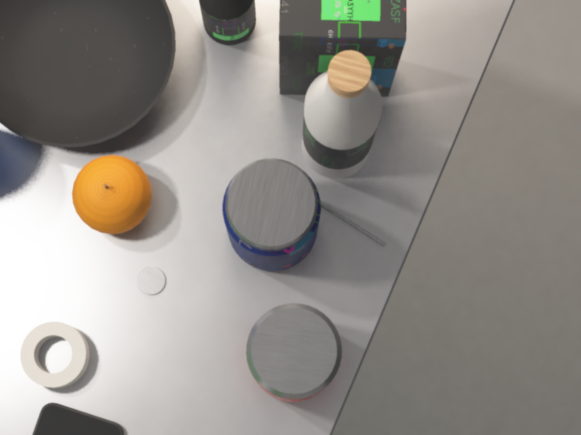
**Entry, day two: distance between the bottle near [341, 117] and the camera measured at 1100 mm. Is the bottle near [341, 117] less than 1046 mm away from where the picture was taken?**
no

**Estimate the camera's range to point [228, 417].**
That's 1257 mm.

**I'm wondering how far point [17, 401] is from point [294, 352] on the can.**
I get 312 mm.

